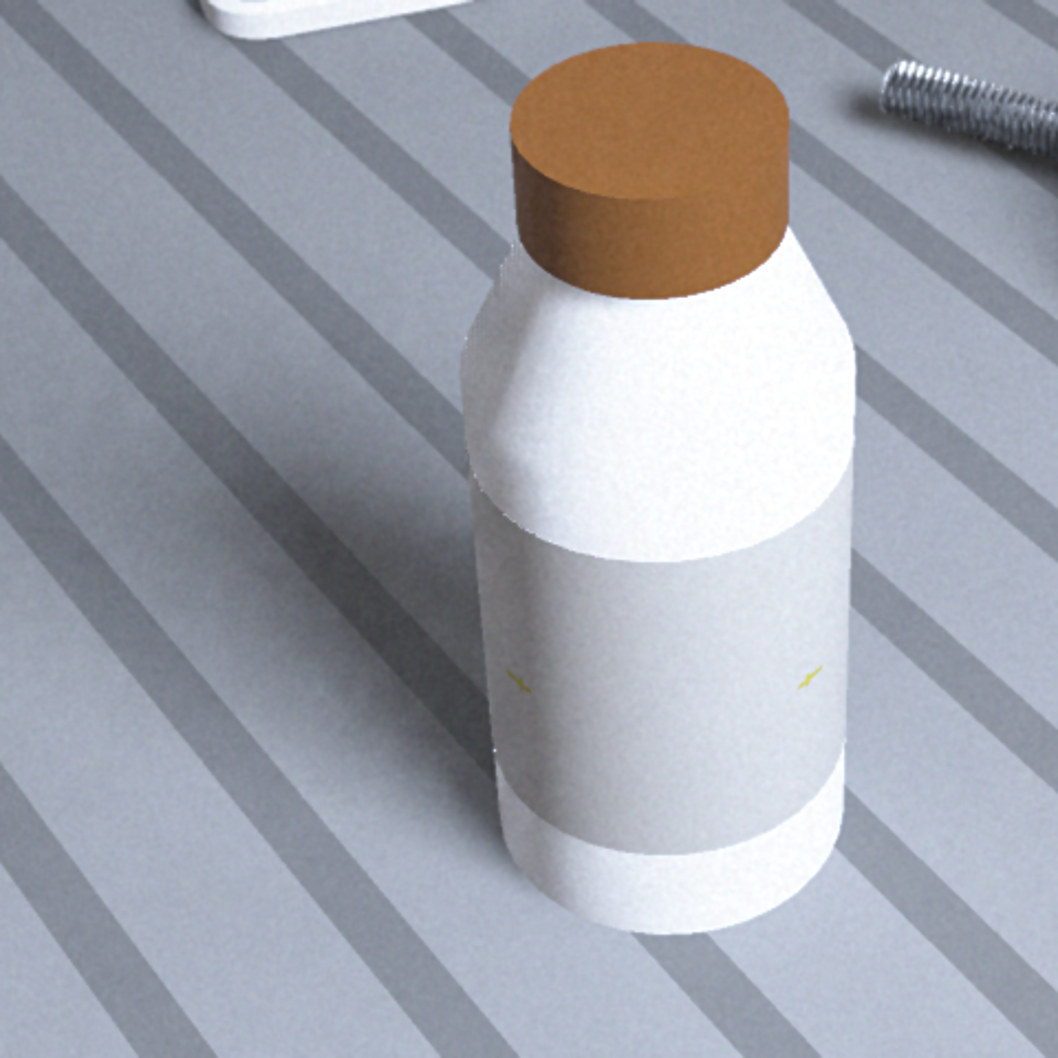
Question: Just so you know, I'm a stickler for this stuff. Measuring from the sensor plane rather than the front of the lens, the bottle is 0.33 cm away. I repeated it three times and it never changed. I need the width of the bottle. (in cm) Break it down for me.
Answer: 0.33 cm can't be right, so I'll go by the picture.
Distance from the camera ≈ 32.8 cm
Edges: (470, 488), (851, 488)
Size in pixels = 851 − 470 = 381 px
Focal length ≈ 2860 px
Physical size = distance from the camera × size in pixels / focal length = 32.8 × 381 / 2860 = 4.4 cm
